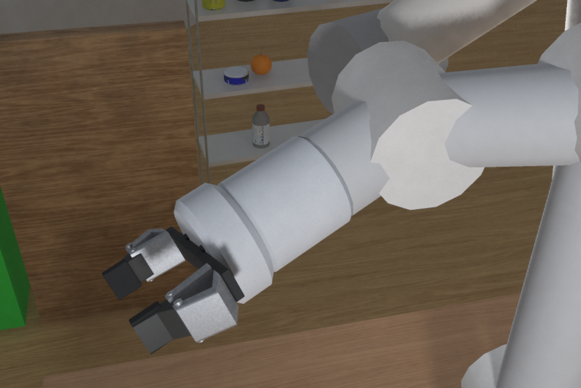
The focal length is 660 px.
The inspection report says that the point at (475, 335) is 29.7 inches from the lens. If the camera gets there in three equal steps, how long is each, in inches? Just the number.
9.9
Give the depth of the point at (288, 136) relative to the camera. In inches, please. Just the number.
86.4
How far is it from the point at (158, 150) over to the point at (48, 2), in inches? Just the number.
56.8
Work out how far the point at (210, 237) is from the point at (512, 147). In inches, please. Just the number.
6.3
